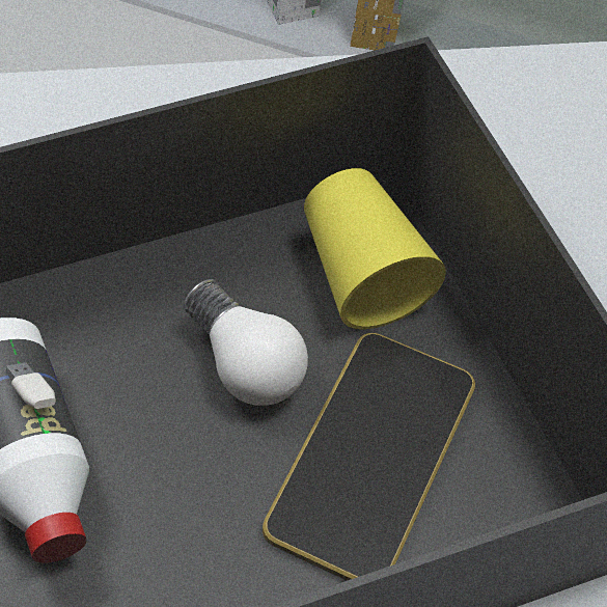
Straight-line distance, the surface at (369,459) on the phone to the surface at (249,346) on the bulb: 94 millimetres.
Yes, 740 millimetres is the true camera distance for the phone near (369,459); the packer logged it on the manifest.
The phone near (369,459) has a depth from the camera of 740 millimetres.
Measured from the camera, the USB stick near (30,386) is 689 millimetres away.
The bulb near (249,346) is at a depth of 729 millimetres.
